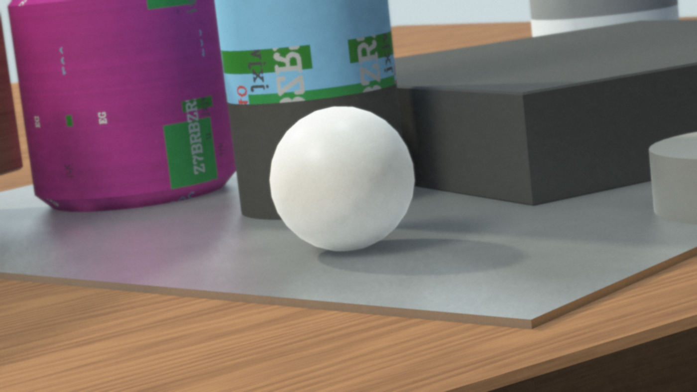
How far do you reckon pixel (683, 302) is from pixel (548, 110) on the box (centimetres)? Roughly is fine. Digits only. 14
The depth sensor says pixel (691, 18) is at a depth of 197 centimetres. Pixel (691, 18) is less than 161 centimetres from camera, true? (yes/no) No
